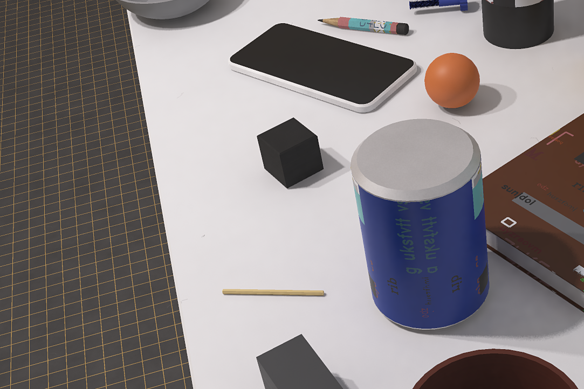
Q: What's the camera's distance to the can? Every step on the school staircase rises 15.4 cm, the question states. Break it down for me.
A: Real size ~ 7.1 cm
Endpoints: (361, 228), (484, 220)
Size in the image = sqrt((484 - 361)**2 + (228 - 220)**2) = 123 px
Focal length ~ 1000 px
Distance = focal length * real size / size in the image = 1000 * 7.1 / 123 = 57.7 cm
